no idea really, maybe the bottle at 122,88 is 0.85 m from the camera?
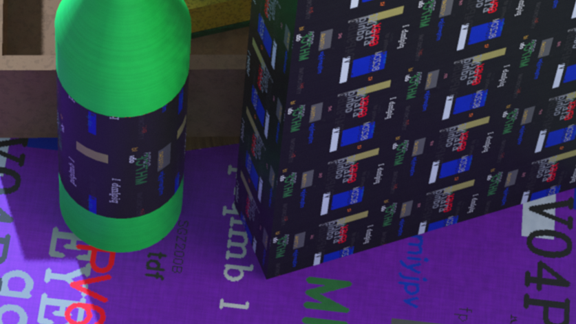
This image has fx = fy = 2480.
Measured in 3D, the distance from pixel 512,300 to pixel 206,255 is 0.19 m.
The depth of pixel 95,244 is 1.51 m.
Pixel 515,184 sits 1.52 m from the camera.
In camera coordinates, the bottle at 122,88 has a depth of 1.36 m.
